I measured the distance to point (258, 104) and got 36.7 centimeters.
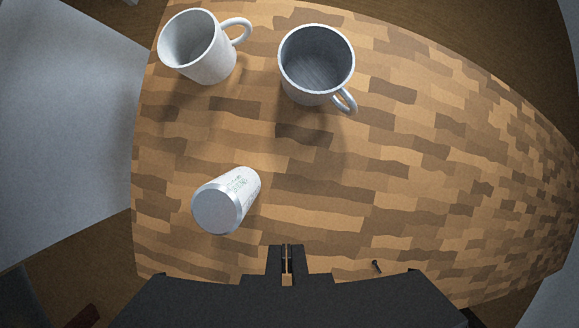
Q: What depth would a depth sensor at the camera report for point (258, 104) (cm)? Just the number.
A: 36.7
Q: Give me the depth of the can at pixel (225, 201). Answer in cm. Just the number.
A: 22.4
